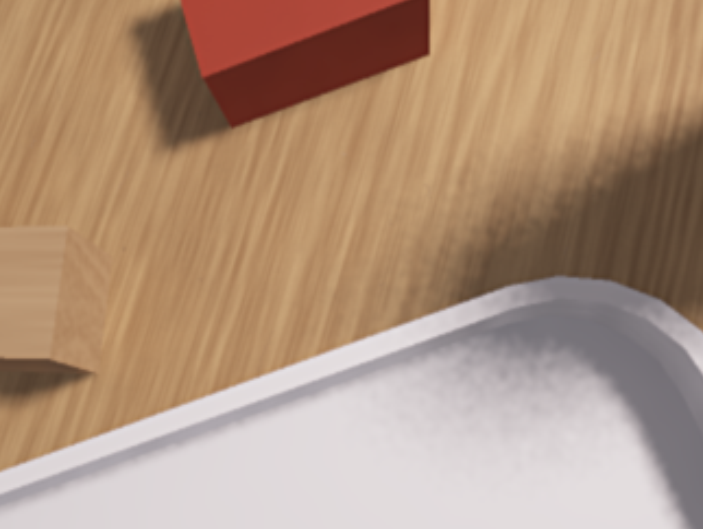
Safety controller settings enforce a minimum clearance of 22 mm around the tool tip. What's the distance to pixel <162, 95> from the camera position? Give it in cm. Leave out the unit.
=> 21
